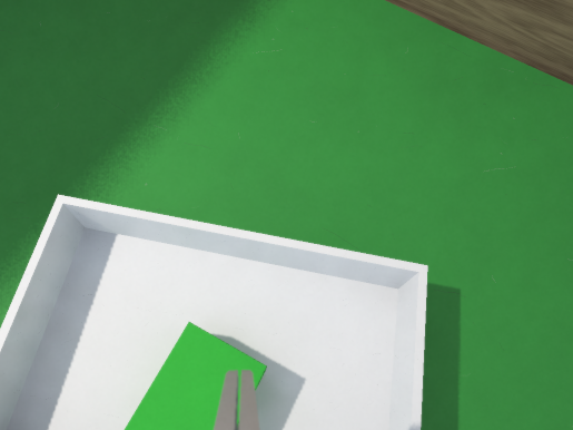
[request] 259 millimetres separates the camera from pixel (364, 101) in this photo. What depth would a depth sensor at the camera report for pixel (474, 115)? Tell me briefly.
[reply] 260 millimetres from the camera.
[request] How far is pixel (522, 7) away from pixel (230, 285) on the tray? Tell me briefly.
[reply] 220 millimetres
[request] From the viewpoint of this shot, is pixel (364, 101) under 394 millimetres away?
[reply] yes
